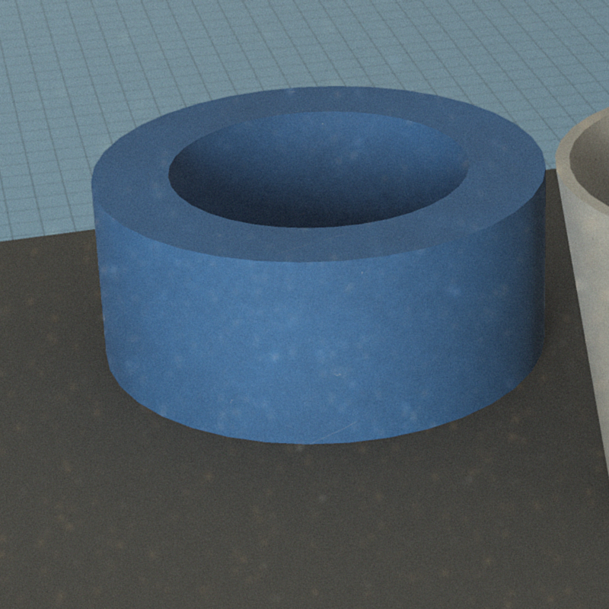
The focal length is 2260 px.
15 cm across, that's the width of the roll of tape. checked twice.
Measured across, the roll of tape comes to 15 cm.
